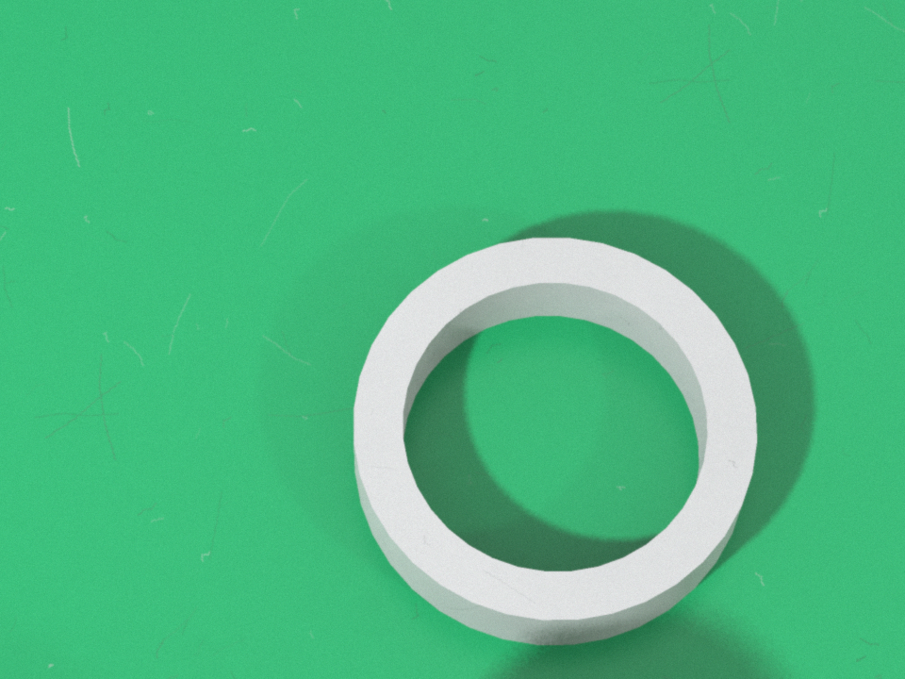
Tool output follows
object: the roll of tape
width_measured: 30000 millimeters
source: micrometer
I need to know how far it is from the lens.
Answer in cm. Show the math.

30000 millimeters can't be right, so I'll go by the picture.
Physical span ≈ 10.0 cm
Opposite edges: (353, 441), (756, 441)
Span in the image = 756 − 353 = 403 px
Focal length ≈ 3290 px
Depth = focal length × physical span ÷ span in the image = 3290 × 10.0 ÷ 403 = 81.6 cm
